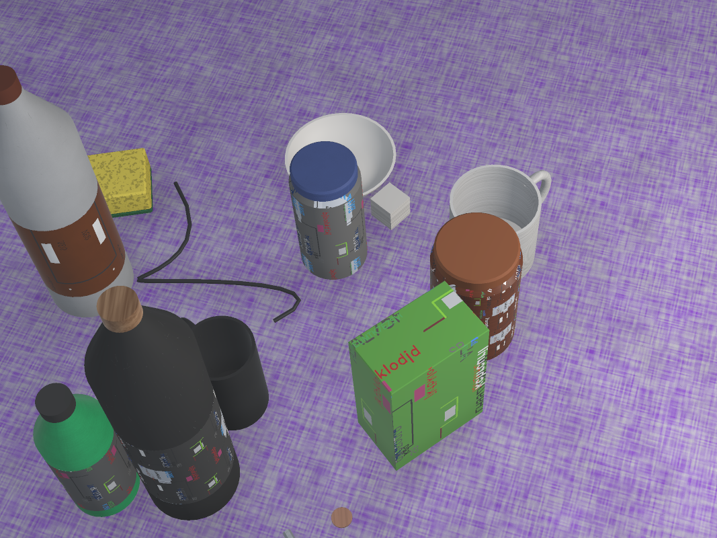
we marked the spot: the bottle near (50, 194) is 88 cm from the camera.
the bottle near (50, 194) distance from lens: 88 cm.
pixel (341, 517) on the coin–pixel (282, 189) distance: 33.8 cm.
